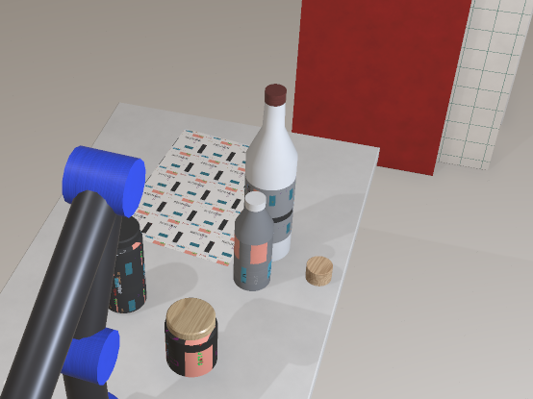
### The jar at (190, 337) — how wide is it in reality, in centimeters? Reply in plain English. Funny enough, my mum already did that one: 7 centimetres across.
You said it's 7 centimetres.

